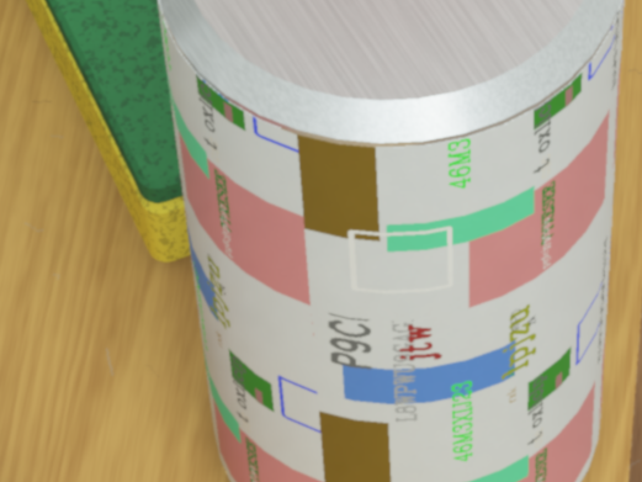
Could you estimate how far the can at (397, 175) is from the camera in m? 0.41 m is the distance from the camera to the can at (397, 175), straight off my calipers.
0.41 m.
